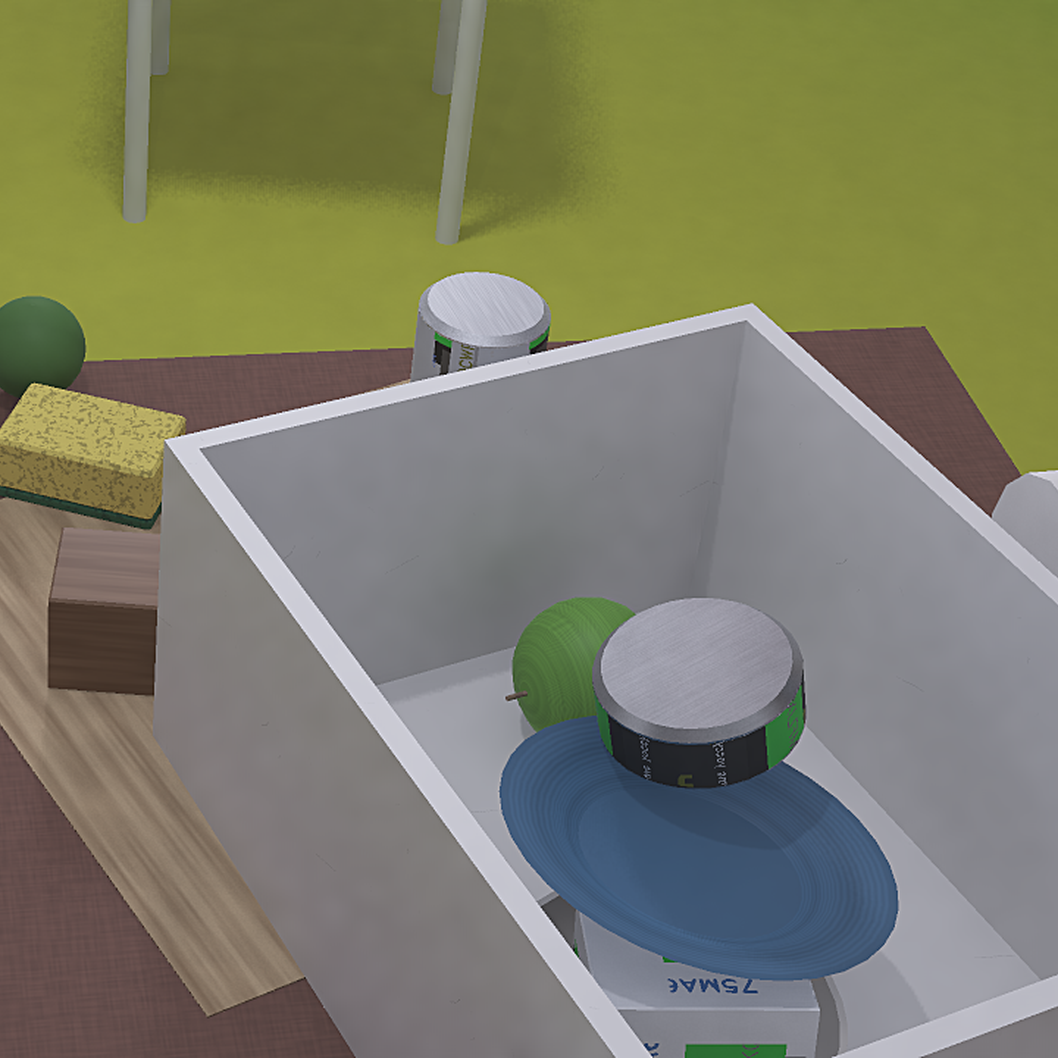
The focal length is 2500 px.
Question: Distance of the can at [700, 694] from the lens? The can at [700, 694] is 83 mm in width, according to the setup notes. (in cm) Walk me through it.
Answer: Physical span ~ 8.3 cm (from the question)
Endpoints: (595, 700), (804, 686)
Span in pixels = sqrt((804 - 595)**2 + (700 - 686)**2) = 209 px
Distance from the camera = focal length * physical span / span in pixels = 2500 * 8.3 / 209 = 99.3 cm
